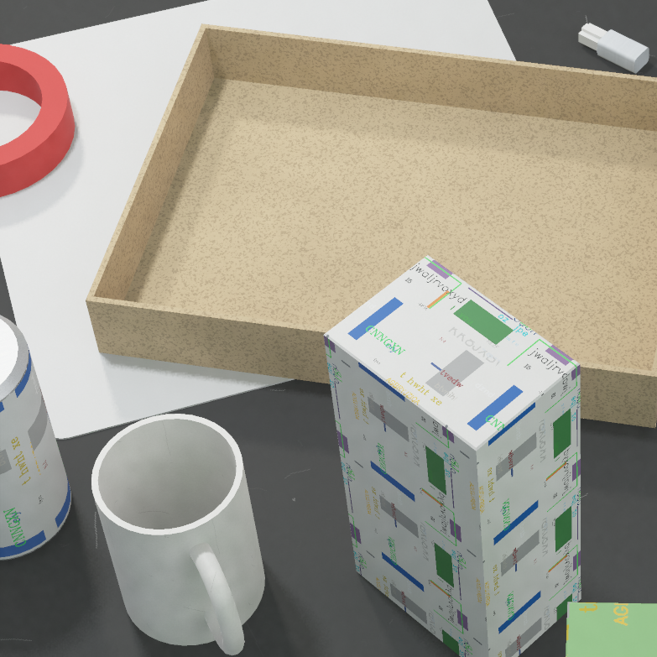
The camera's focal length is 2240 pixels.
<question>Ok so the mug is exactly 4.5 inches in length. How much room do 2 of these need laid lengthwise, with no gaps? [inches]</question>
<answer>9 inches</answer>
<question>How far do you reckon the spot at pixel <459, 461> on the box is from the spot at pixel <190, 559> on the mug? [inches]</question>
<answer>about 6.3 inches</answer>
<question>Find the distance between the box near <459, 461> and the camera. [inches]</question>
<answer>about 37.3 inches</answer>
